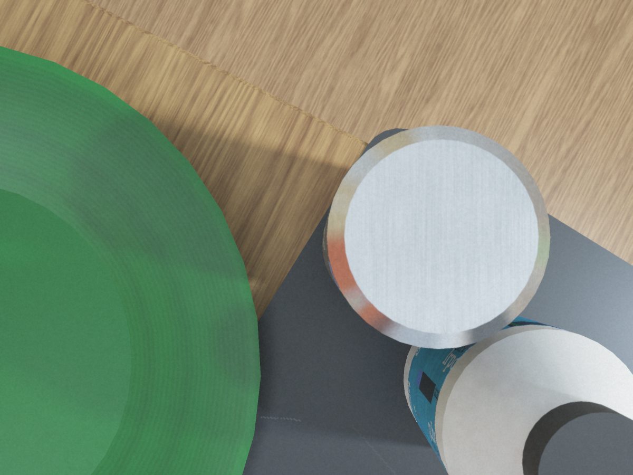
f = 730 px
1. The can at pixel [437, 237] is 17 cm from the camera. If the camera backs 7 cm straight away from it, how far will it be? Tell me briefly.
That comes to 24 cm.
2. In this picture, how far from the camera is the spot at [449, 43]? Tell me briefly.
92.1 cm from the camera.
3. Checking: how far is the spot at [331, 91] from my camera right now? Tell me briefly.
That's 92 cm.
